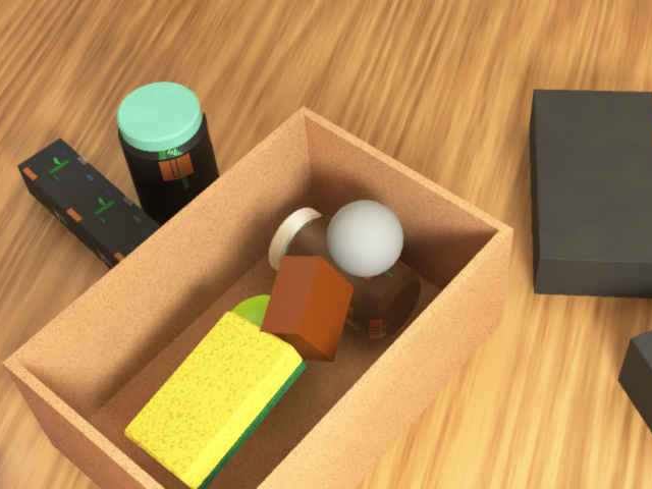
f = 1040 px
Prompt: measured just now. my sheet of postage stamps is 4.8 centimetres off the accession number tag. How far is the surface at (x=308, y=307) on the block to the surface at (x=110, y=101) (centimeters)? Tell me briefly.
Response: Looks like 40.7 cm.

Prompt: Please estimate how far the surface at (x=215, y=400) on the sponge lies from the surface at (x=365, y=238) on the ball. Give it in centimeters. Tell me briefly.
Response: ~15.6 cm

